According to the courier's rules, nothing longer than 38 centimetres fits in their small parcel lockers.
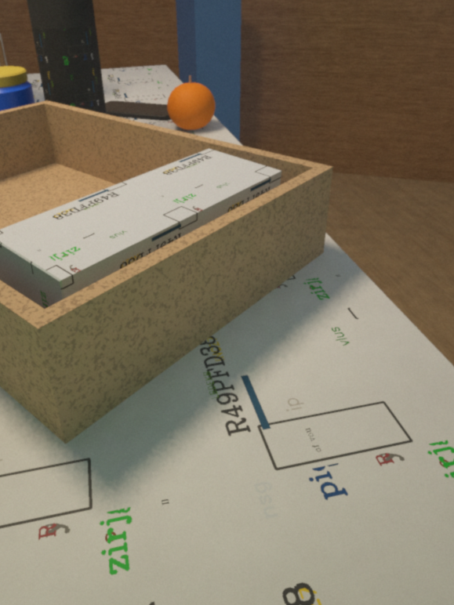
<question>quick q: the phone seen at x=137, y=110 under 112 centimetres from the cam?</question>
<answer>yes</answer>
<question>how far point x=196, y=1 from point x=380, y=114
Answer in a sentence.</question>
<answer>Taking depth into account, point x=196, y=1 and point x=380, y=114 are 124 centimetres apart.</answer>
